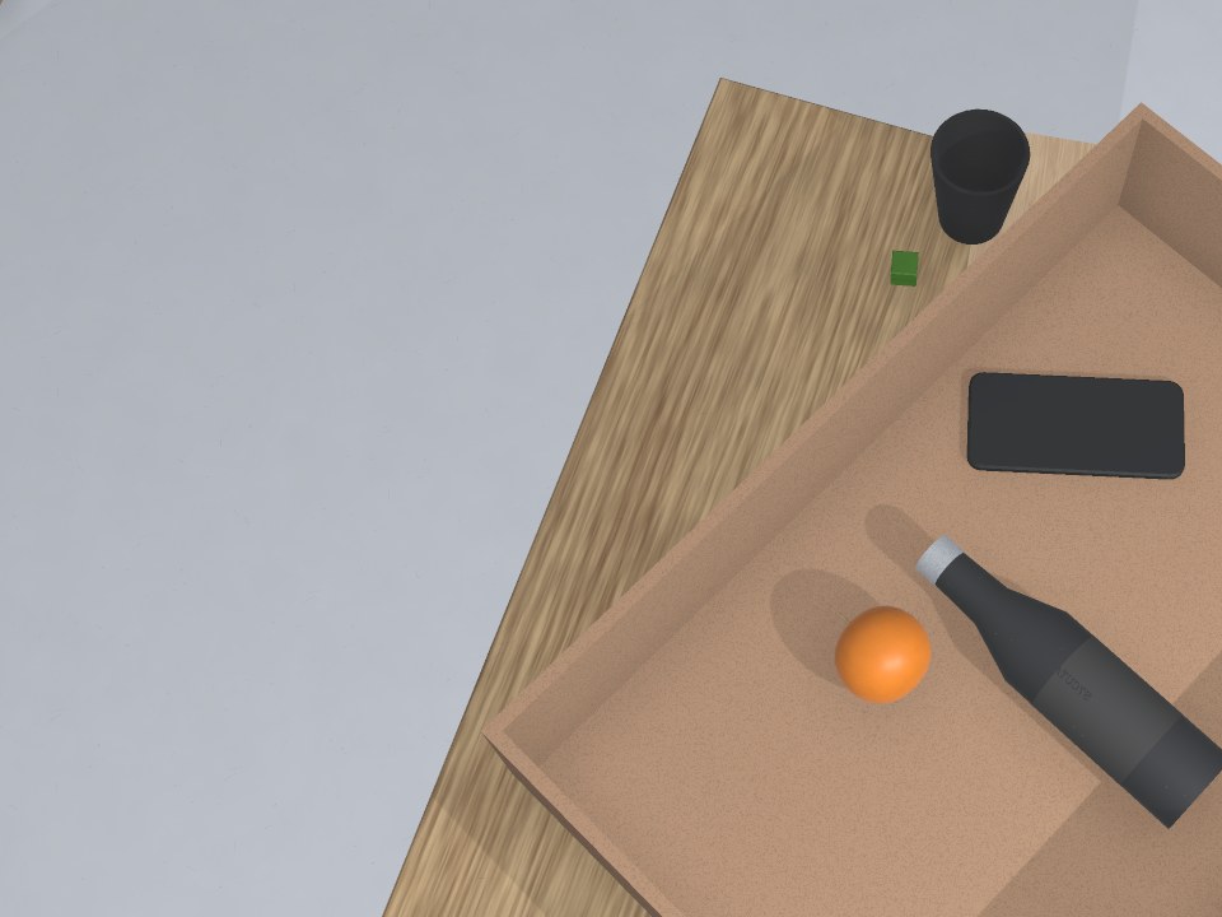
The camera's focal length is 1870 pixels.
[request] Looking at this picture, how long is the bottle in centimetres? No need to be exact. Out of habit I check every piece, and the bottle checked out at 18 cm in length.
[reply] 18 cm
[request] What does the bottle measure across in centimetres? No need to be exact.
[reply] around 5 cm
